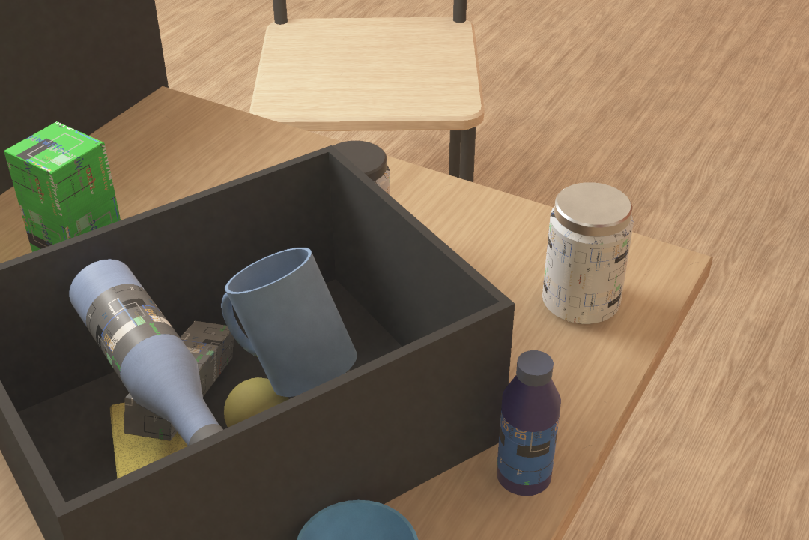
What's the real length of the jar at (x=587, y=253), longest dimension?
around 146 mm

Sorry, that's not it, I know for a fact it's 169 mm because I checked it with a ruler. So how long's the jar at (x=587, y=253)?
169 mm end to end.

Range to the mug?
It's 1067 mm away.

